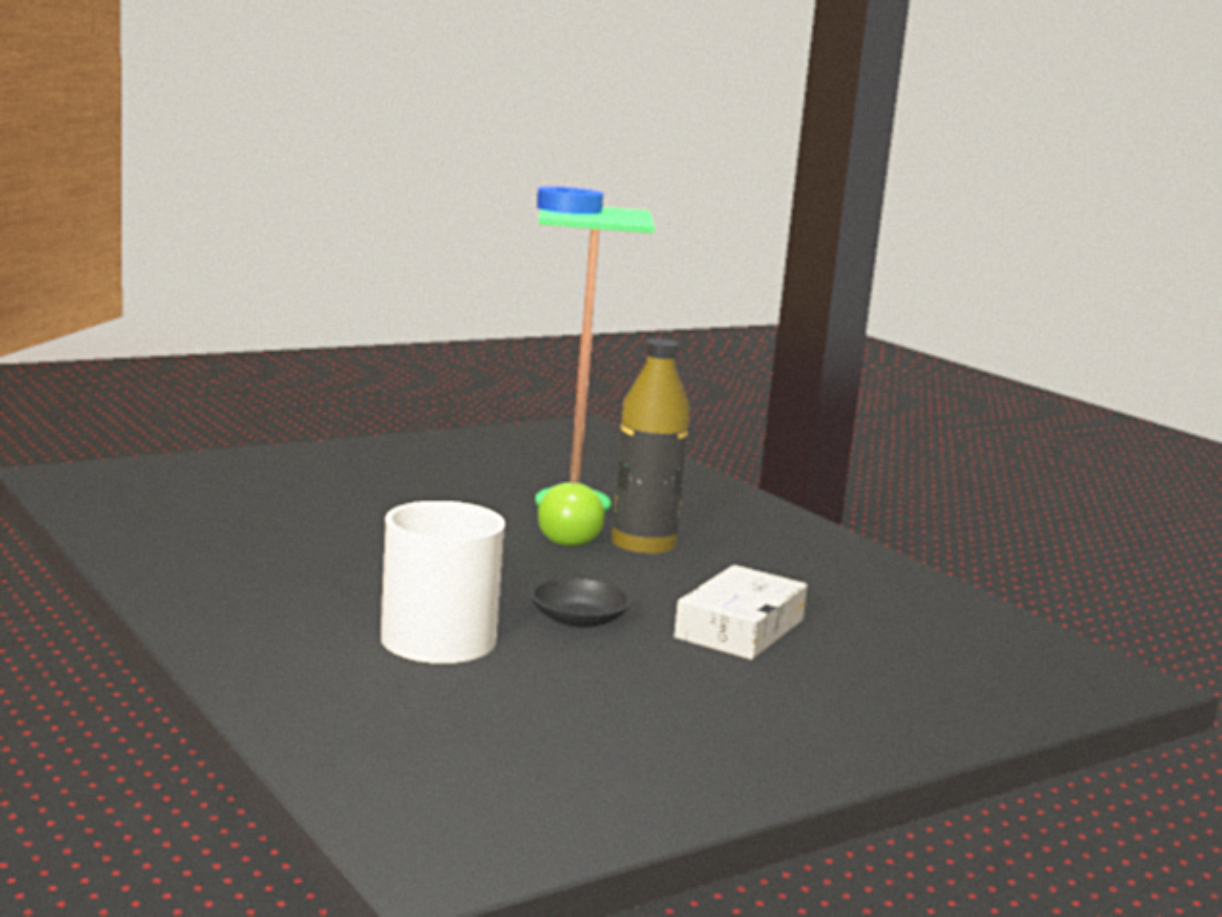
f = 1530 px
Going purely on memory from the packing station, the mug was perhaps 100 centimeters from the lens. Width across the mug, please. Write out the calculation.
Depth ≈ 117.7 cm
Endpoints: (384, 579), (498, 585)
Apparent span = √((498 - 384)² + (585 - 579)²) = 114 px
True span = depth × apparent span / focal length = 117.7 × 114 / 1530 = 8.8 cm
